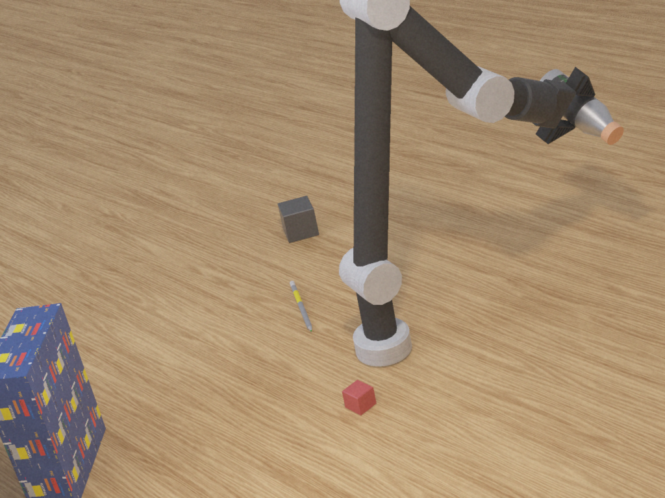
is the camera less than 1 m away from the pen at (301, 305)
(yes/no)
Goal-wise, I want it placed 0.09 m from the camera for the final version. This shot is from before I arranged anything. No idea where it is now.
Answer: No.
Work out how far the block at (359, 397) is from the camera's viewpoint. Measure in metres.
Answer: 1.44 m.
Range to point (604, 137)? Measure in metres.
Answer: 1.54 m.
